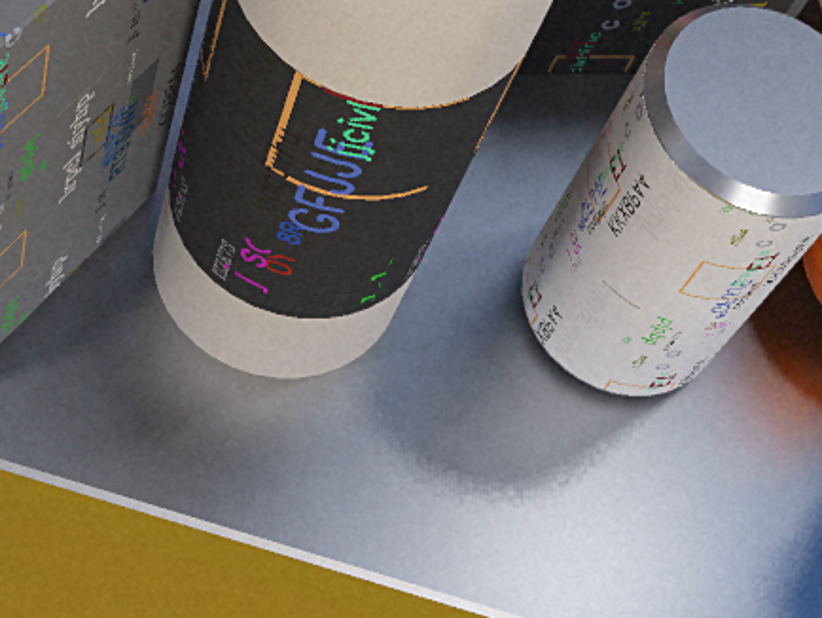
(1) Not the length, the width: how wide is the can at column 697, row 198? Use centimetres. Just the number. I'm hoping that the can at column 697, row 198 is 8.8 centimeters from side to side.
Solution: 6.2
